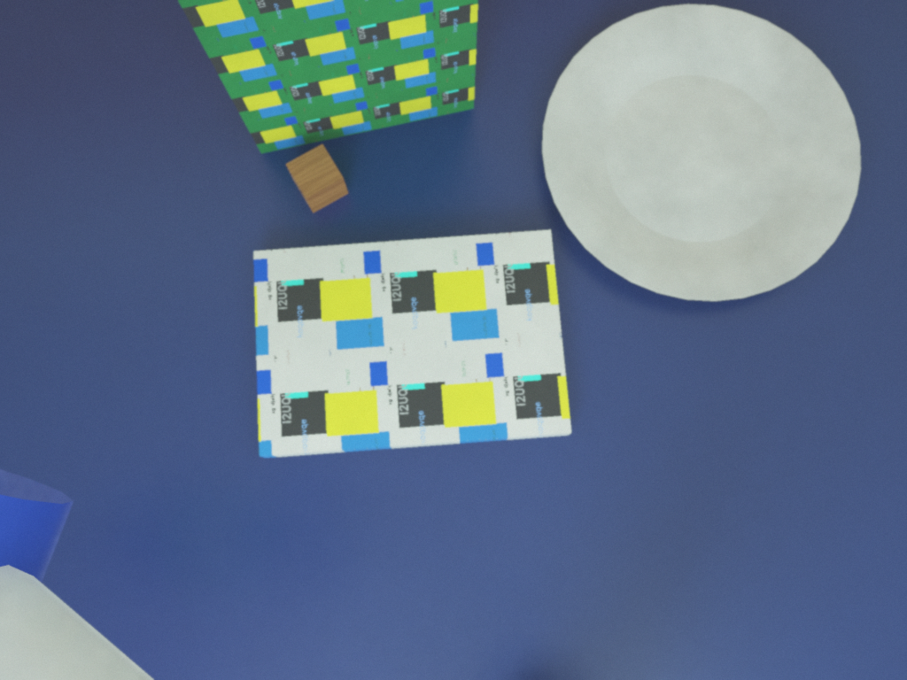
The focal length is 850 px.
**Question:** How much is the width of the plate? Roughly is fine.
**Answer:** roughly 27 centimeters

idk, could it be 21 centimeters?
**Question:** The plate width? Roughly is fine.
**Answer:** 27 centimeters or so.

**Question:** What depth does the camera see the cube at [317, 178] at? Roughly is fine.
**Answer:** 70 centimeters from the camera.

